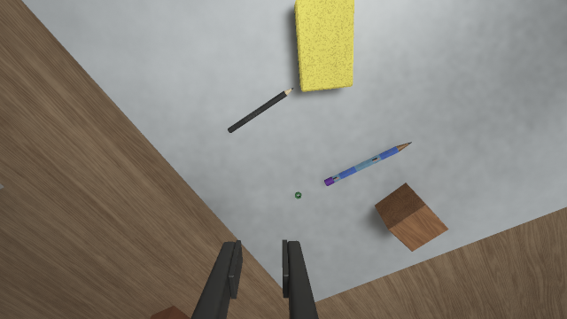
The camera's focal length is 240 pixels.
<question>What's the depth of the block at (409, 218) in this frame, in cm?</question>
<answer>32.7</answer>
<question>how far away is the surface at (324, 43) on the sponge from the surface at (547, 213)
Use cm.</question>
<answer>46.7</answer>
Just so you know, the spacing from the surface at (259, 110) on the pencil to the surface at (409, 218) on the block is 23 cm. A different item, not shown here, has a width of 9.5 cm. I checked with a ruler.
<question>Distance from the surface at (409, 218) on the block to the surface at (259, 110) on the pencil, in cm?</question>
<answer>23</answer>
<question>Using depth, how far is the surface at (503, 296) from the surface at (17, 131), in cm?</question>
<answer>240.5</answer>
